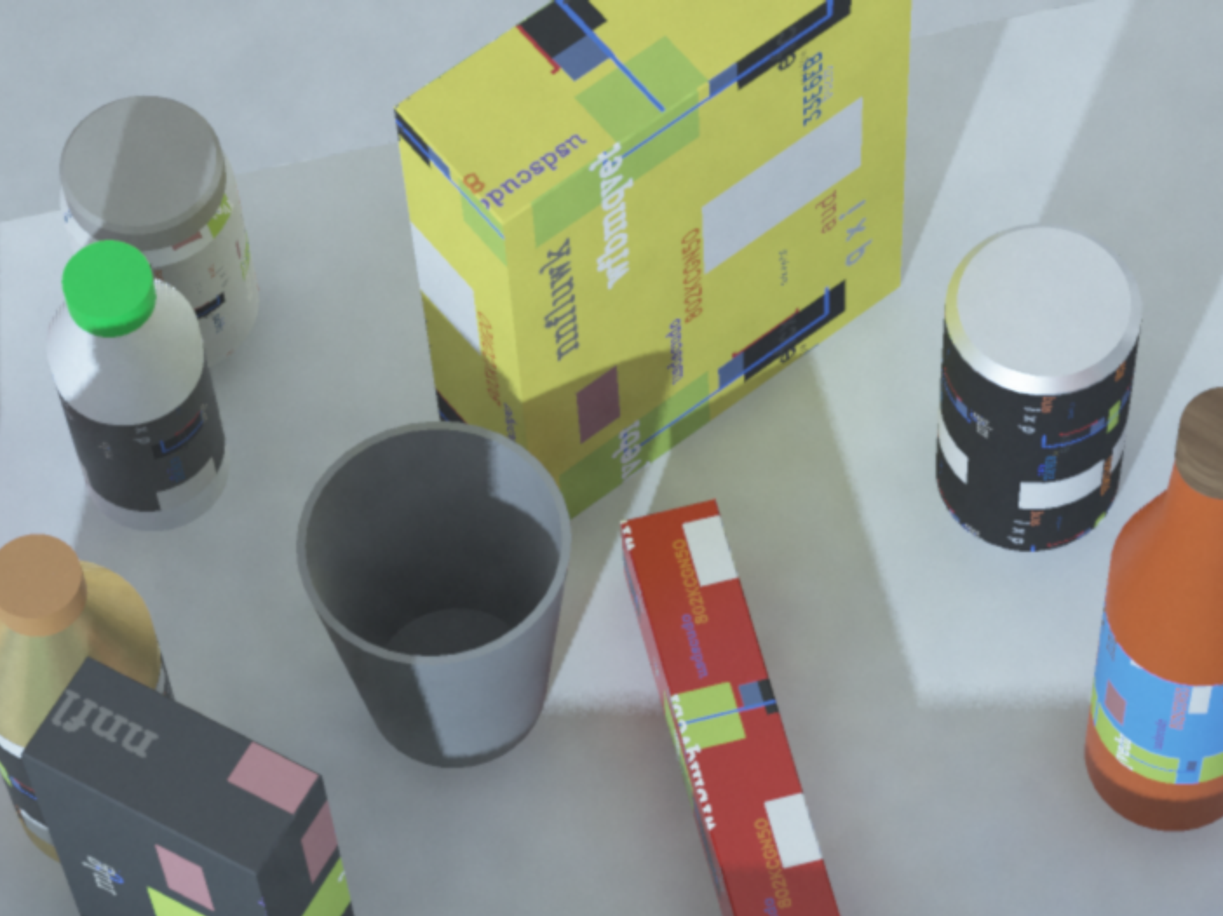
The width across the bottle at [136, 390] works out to 0.05 metres.
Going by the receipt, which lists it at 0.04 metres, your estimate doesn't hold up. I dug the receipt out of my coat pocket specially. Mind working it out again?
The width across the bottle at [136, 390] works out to 0.04 metres.
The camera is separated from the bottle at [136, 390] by 1.16 metres.
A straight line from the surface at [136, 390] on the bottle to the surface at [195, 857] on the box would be 0.17 metres long.
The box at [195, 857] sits 1.05 metres from the camera.
